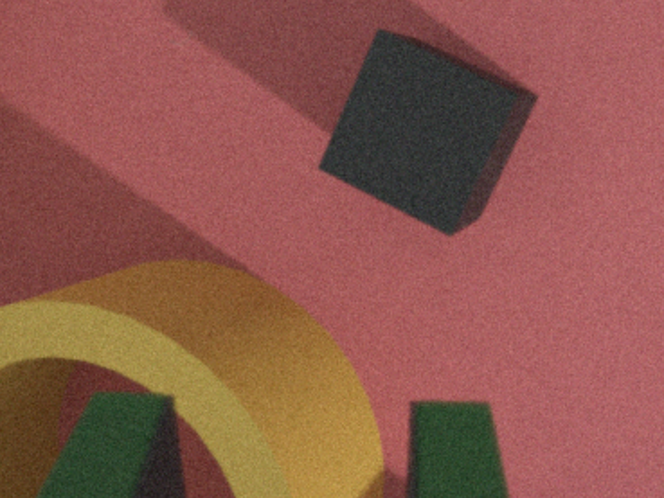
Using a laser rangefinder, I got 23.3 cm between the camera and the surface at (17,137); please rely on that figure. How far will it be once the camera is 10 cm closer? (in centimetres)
13.3 cm

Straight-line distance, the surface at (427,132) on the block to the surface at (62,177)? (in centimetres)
10.4 cm

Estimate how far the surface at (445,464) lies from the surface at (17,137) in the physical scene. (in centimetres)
17.9 cm

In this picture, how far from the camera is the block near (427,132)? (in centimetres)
16.8 cm

